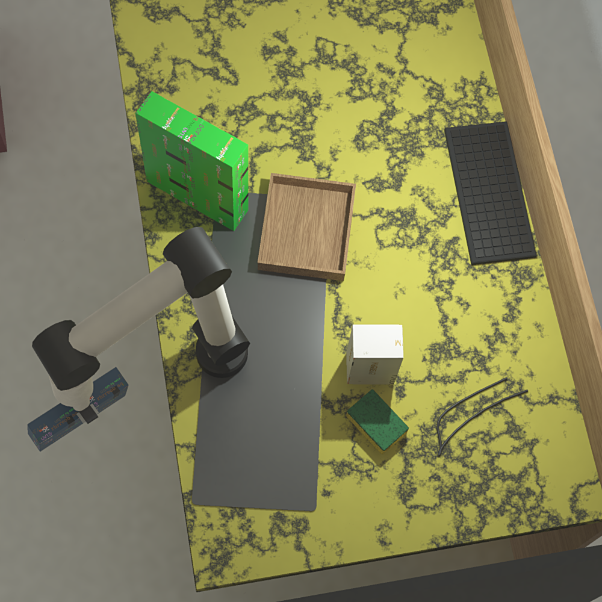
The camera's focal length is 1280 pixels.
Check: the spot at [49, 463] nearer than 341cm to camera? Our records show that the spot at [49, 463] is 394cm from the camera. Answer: no
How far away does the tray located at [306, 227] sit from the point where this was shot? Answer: ~312cm
